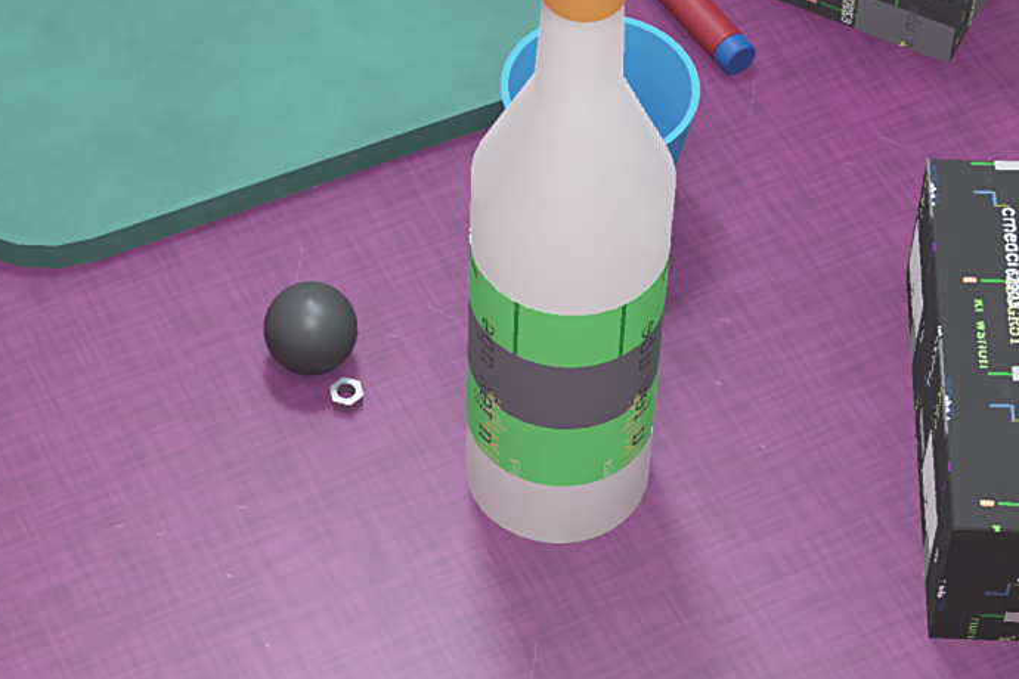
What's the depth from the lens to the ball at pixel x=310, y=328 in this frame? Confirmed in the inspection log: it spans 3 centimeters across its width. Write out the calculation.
Physical size ≈ 3.0 cm (given)
Opposite edges: (263, 329), (356, 329)
Size in the image = 356 - 263 = 93 px
Focal length ≈ 3300 px
Depth = focal length × physical size / size in the image = 3300 × 3.0 / 93 = 106.5 cm
